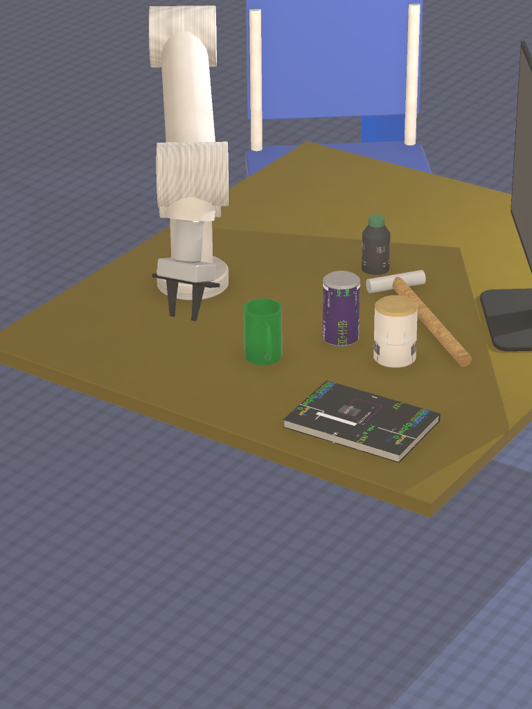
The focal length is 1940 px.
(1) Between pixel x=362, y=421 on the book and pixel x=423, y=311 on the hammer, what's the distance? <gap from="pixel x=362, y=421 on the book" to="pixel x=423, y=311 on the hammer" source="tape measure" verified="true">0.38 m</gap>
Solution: 0.38 m
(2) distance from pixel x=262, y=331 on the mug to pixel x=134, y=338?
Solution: around 0.26 m
